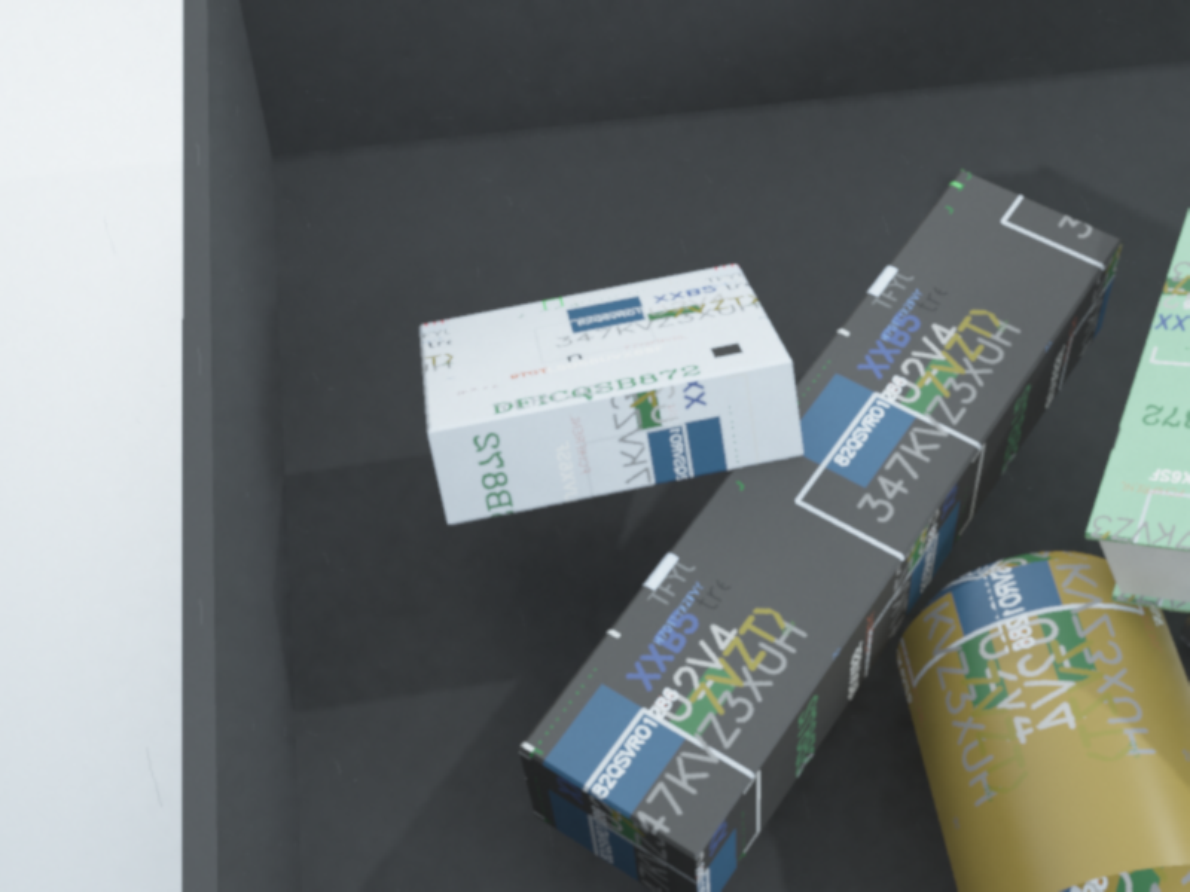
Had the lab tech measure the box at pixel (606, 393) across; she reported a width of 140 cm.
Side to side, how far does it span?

That 140 cm doesn't fit this picture. I'd estimate 8.4 cm.

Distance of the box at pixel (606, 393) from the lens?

42.8 cm

